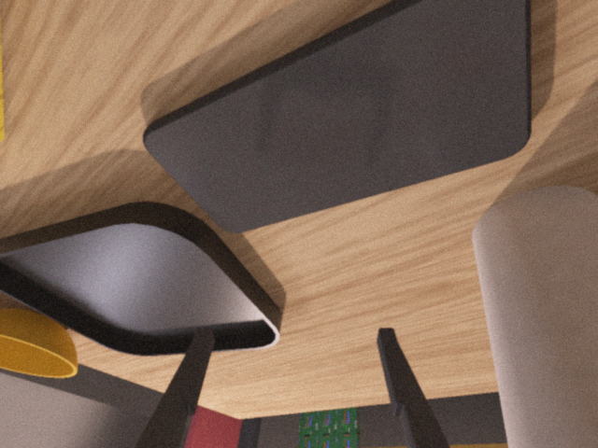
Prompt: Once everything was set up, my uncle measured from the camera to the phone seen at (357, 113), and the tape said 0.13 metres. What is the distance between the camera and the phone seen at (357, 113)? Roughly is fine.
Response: 0.13 metres.

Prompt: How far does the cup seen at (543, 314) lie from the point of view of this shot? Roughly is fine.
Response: 0.12 metres.

